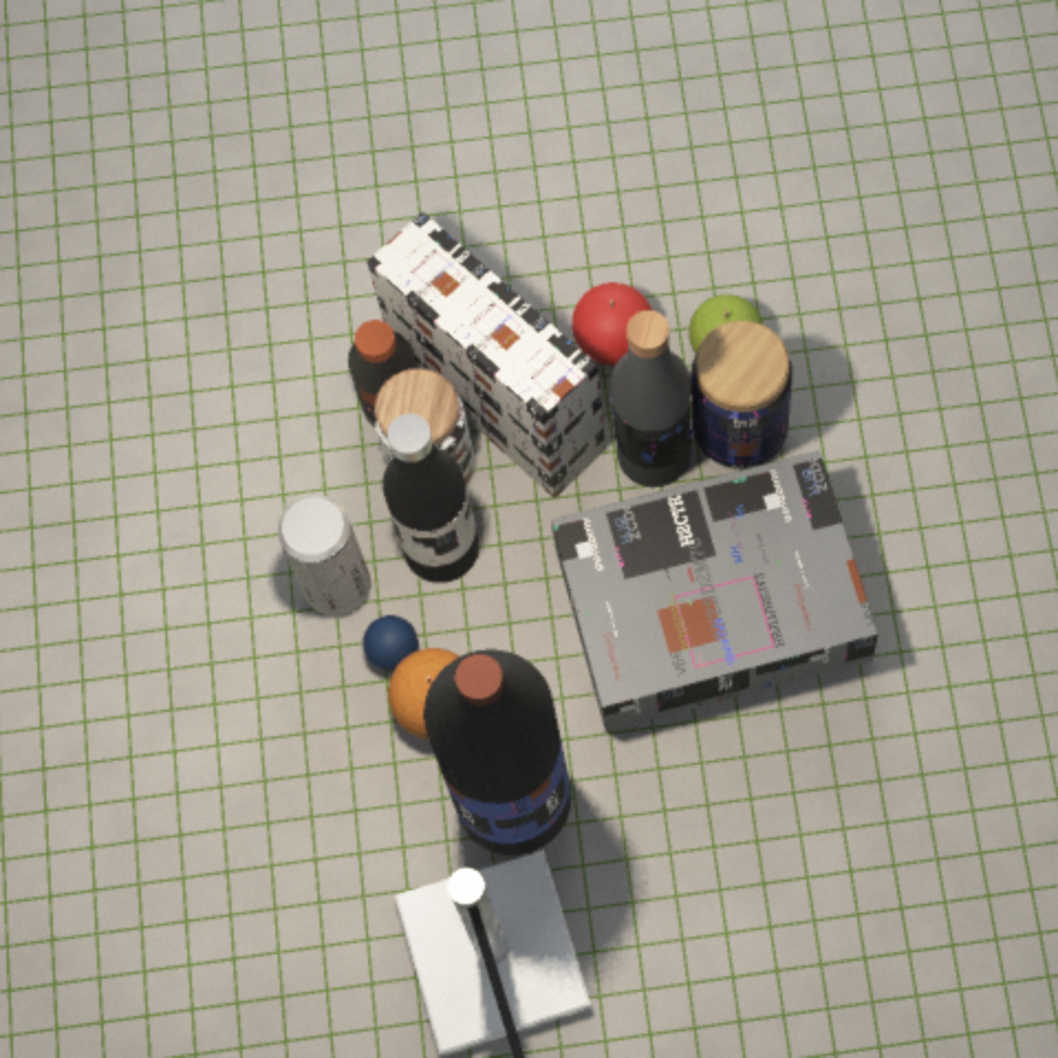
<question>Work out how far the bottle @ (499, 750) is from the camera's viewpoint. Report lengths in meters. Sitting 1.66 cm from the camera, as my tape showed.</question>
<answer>That 1.66 cm doesn't fit this picture. I'd estimate 1.66 metres.</answer>
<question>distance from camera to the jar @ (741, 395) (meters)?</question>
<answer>I'd estimate 1.89 metres.</answer>
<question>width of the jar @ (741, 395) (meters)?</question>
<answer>It measures about 0.07 metres.</answer>
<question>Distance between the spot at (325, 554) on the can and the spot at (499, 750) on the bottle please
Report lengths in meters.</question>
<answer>~0.26 metres</answer>
